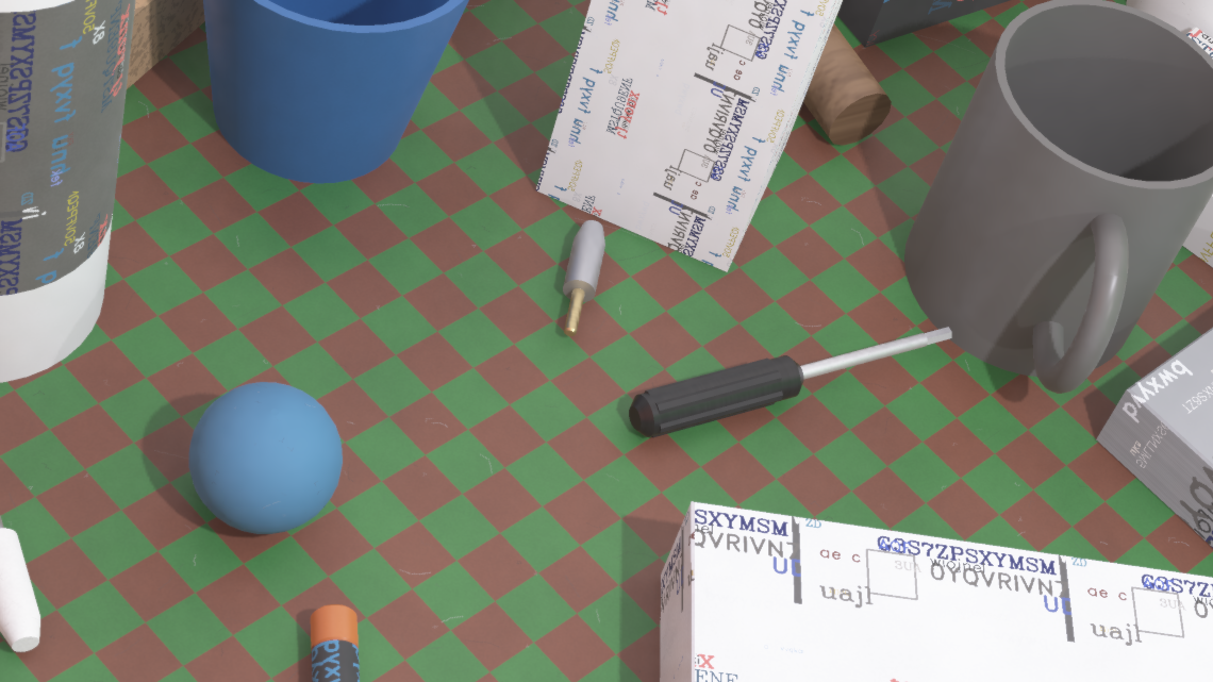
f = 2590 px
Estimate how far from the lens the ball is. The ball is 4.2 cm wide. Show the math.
Real span = 4.2 cm (given)
Edges: (202, 499), (328, 416)
Apparent span = sqrt((328 - 202)**2 + (499 - 416)**2) = 151 px
Depth = focal length * real span / apparent span = 2590 * 4.2 / 151 = 72.0 cm
